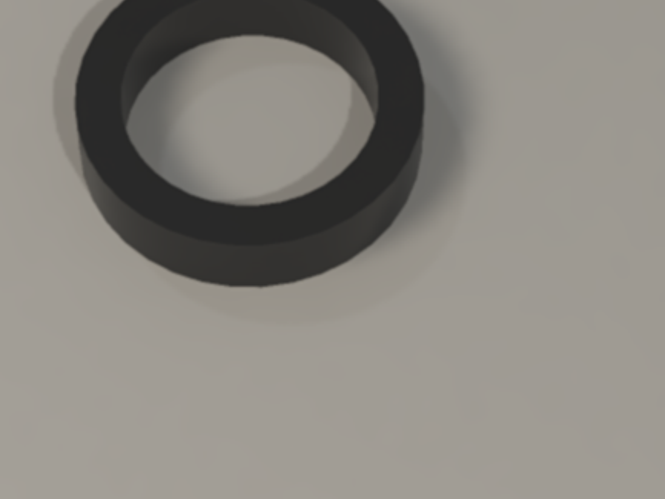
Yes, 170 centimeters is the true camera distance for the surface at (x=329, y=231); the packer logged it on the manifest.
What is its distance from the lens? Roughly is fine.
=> 170 centimeters
